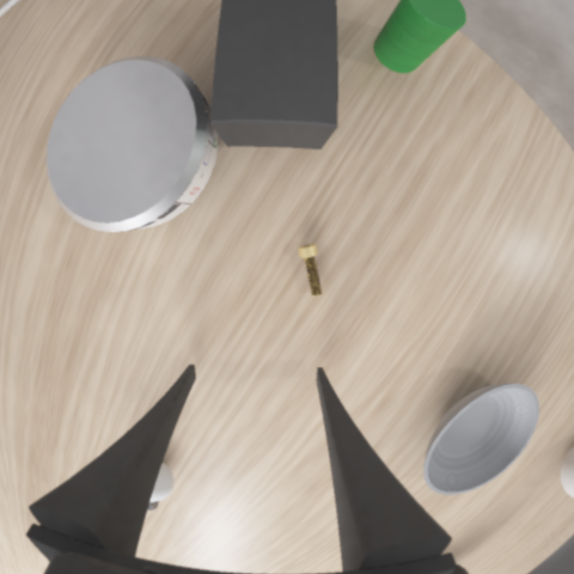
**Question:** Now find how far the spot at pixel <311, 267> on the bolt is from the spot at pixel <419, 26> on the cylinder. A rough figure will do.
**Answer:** 13 centimeters

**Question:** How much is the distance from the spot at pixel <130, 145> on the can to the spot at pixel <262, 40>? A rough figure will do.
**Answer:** 7 centimeters

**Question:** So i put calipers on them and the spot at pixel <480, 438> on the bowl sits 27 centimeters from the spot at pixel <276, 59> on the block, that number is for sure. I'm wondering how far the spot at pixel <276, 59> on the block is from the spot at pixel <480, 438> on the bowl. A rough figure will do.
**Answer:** 27 centimeters

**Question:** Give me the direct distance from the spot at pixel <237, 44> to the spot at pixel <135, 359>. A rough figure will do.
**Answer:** 17 centimeters

